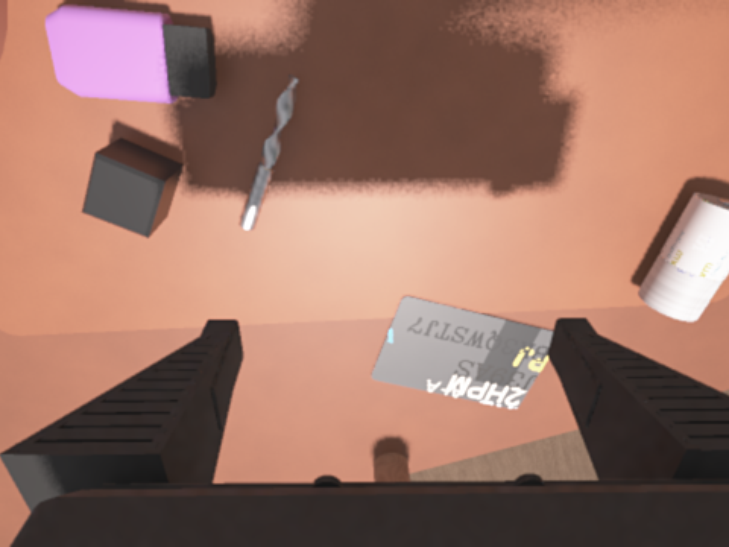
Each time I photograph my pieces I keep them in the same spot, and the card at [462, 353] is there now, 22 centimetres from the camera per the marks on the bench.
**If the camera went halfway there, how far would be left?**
11 centimetres

